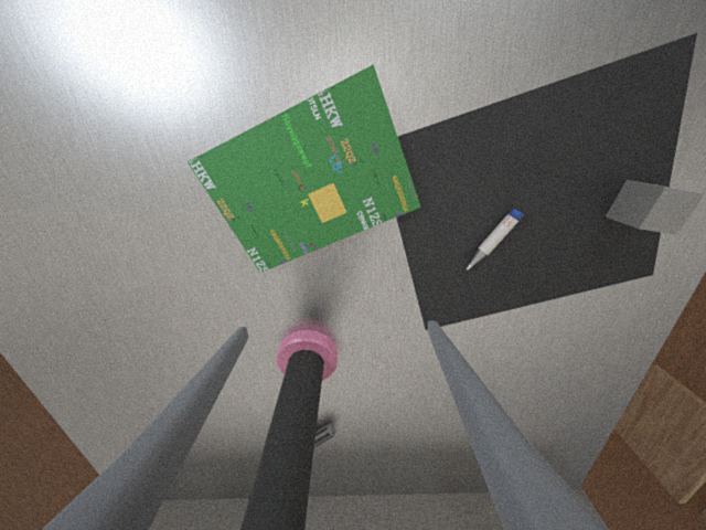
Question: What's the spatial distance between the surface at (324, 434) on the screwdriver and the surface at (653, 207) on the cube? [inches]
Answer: about 21.2 inches

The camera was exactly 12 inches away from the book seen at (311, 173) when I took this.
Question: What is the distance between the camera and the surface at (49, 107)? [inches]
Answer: about 11.3 inches

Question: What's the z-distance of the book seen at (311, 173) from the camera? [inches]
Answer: 12 inches

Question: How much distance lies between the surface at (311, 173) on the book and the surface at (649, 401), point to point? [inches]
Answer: about 85.7 inches

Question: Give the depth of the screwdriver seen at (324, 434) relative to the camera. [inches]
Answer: about 19.5 inches

